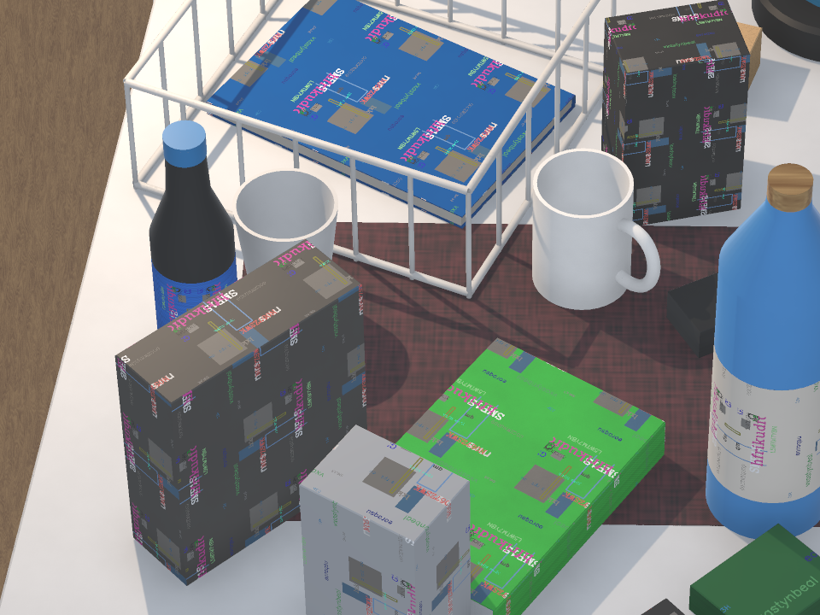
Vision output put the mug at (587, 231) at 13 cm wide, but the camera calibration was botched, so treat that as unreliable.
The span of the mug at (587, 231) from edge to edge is 8 cm.
